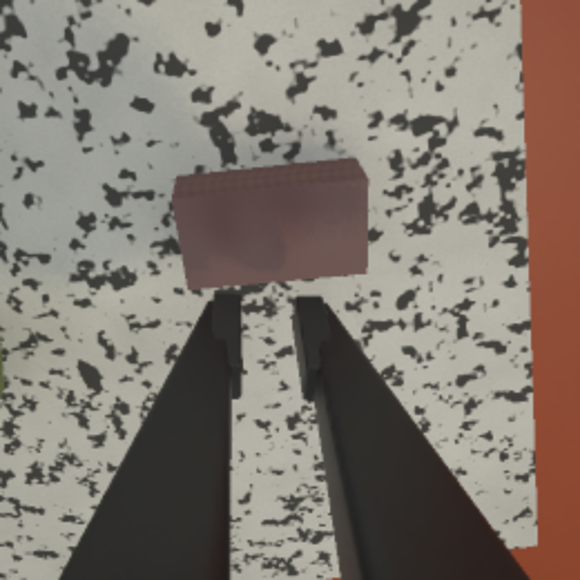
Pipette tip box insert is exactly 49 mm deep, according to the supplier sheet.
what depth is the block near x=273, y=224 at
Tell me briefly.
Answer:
The scene depth at the block near x=273, y=224 is 135 mm.
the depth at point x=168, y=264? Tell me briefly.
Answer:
Along the camera's viewing axis, point x=168, y=264 is 156 mm out.
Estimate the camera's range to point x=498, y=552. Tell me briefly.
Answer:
Along the camera's viewing axis, point x=498, y=552 is 80 mm out.
